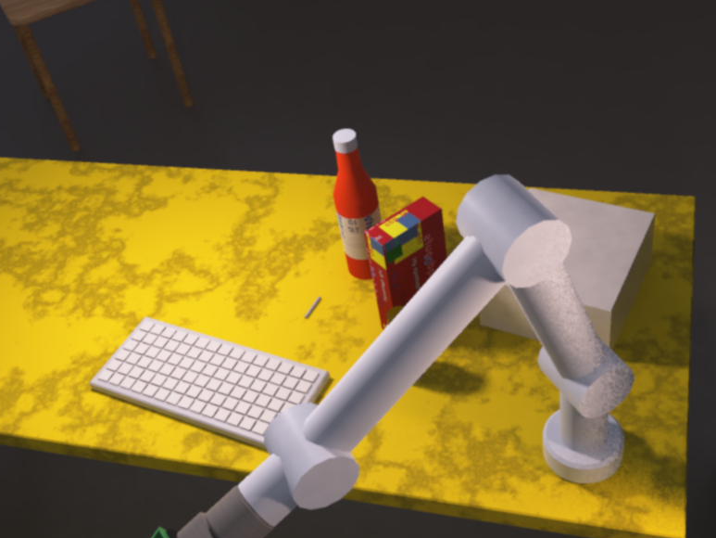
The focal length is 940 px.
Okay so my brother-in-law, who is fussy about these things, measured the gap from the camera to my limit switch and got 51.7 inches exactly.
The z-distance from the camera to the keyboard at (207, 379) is 48.4 inches.
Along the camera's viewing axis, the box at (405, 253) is 46 inches out.
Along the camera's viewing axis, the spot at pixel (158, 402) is 48 inches out.
